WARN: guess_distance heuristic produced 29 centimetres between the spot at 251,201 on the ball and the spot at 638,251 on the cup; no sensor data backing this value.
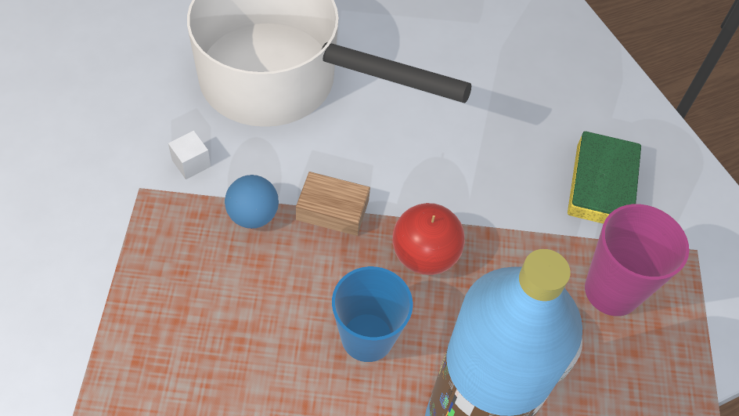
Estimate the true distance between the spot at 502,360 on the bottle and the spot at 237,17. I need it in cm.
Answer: 62.6
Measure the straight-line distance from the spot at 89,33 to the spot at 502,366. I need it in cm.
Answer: 71.5
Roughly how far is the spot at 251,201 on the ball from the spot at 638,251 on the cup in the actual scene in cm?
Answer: 39.9
